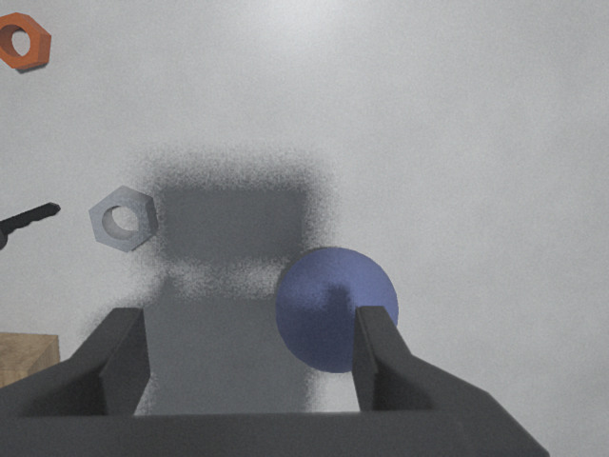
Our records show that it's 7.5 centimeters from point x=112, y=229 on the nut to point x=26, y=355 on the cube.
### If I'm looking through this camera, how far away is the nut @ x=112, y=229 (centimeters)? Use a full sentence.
In camera coordinates, the nut @ x=112, y=229 has a depth of 21.8 centimeters.

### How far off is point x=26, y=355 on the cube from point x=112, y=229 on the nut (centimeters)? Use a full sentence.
The segment joining point x=112, y=229 on the nut and point x=26, y=355 on the cube has a length of 7.5 centimeters.

